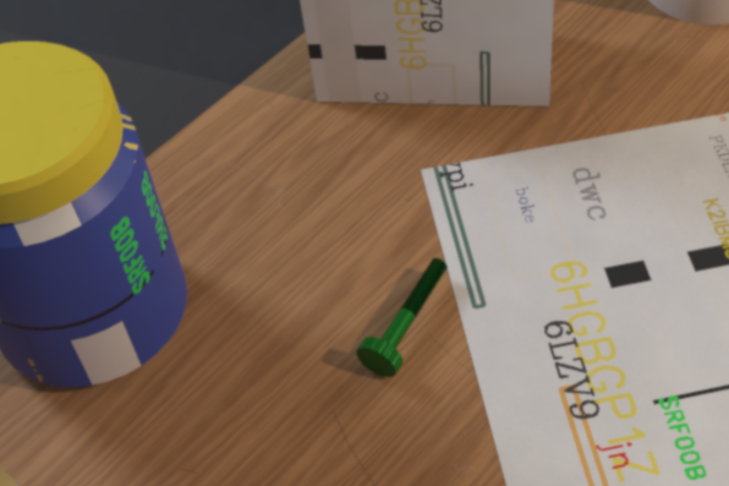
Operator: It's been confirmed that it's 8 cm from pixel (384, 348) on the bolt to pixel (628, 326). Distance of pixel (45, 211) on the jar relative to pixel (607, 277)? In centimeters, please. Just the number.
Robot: 18
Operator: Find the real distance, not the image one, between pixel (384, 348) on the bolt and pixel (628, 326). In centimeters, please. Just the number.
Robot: 8
